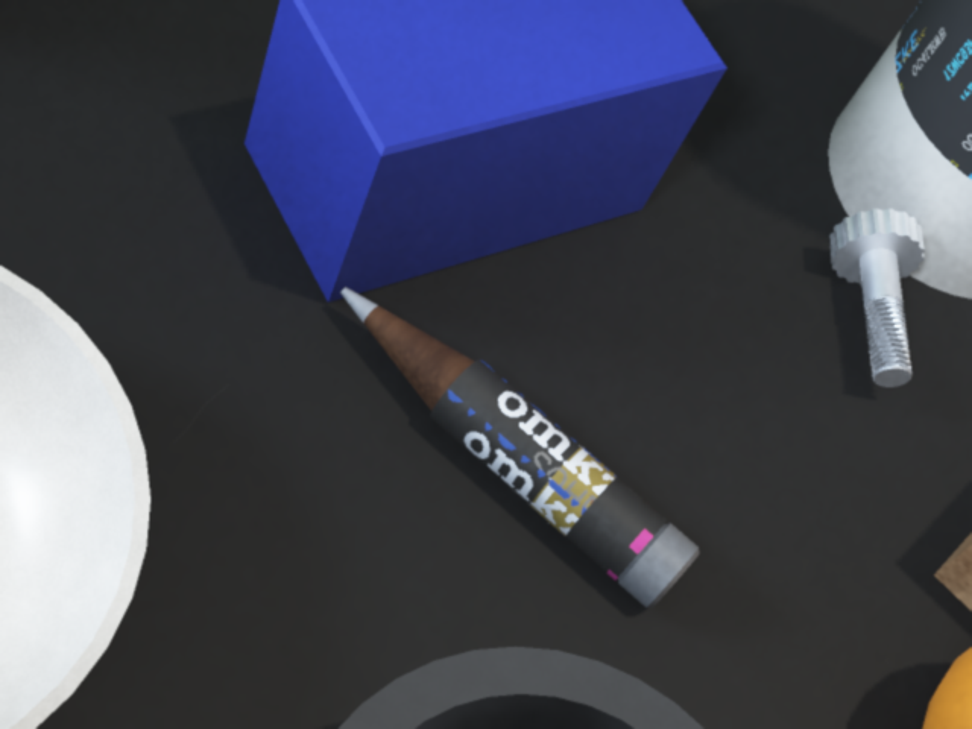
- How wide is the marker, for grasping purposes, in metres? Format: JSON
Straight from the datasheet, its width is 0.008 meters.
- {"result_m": 0.008}
